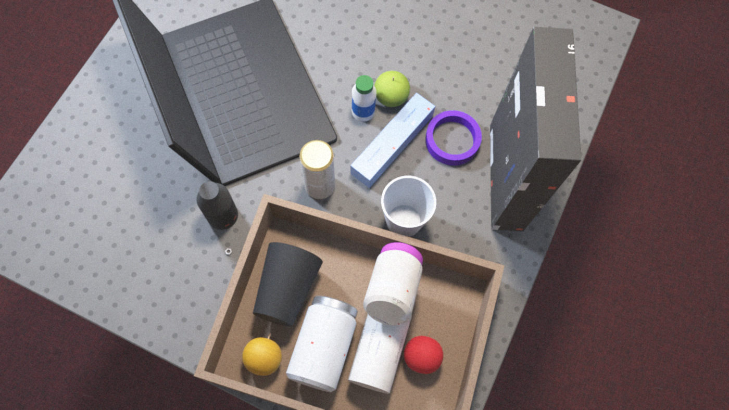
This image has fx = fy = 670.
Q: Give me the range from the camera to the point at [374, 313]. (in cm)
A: Approximately 98.4 cm.
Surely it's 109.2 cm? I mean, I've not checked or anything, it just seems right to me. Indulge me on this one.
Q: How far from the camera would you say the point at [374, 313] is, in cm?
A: Approximately 98.4 cm.
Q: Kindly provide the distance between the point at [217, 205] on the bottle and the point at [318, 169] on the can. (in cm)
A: Approximately 17 cm.
